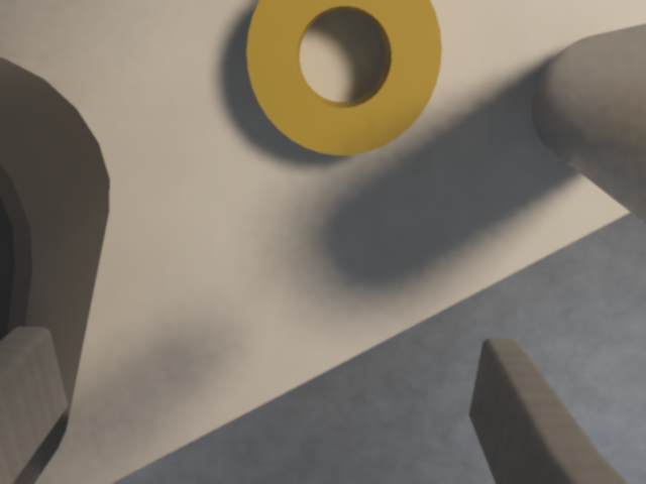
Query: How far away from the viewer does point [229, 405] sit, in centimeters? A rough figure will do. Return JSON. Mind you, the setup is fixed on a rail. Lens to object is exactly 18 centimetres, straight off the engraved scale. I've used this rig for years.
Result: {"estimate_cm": 18}
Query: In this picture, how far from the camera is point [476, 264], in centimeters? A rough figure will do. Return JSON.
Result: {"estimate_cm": 16}
